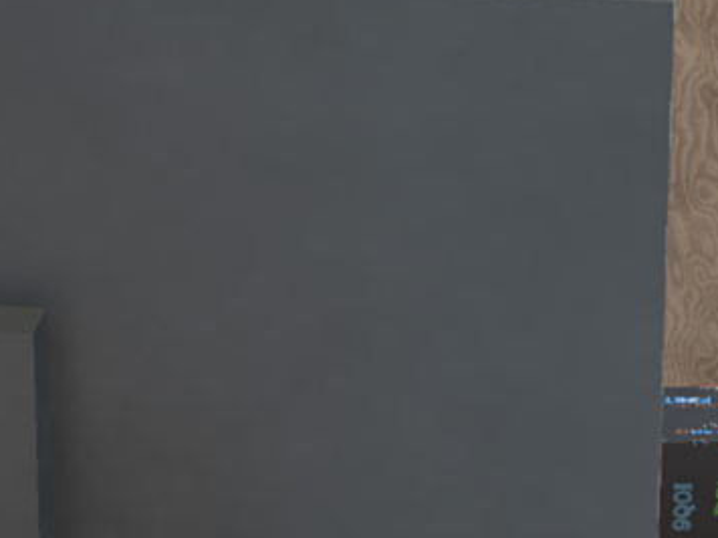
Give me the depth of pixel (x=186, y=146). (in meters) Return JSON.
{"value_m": 1.81}
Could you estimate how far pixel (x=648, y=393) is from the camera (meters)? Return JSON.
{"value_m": 1.82}
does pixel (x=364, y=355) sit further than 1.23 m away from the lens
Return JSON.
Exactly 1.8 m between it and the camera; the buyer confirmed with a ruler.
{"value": true}
